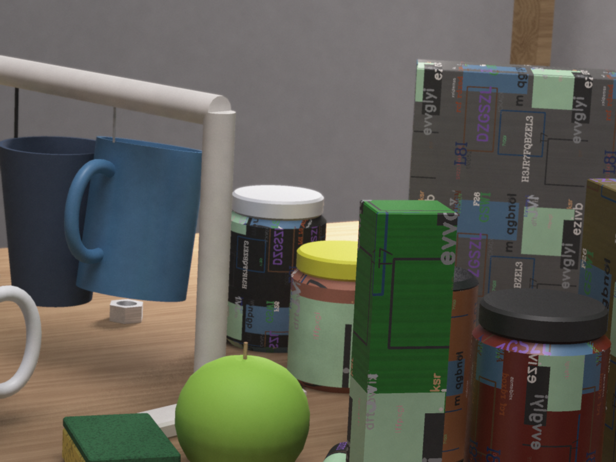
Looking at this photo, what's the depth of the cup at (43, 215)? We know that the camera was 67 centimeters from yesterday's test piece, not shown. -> 134.1 centimeters
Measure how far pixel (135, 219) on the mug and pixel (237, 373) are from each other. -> 21.5 centimeters
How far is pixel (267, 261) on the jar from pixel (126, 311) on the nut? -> 14.7 centimeters
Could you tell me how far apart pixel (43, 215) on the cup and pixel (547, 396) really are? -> 46.3 centimeters
